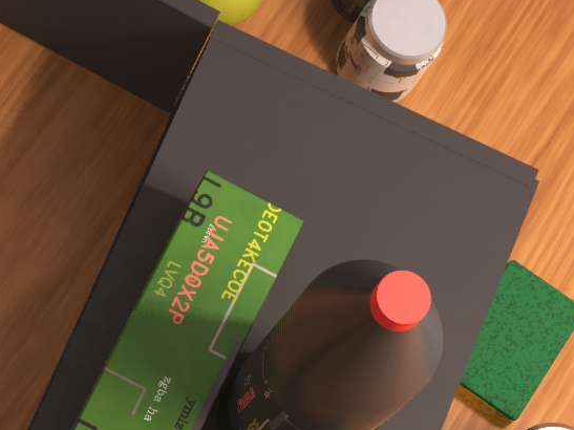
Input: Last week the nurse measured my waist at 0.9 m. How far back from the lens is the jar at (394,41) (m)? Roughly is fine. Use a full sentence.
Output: The scene depth at the jar at (394,41) is 1.8 m.
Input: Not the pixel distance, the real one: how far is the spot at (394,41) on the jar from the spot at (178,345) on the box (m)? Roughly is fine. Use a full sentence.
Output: From the spot at (394,41) on the jar to the spot at (178,345) on the box it is 0.4 m.
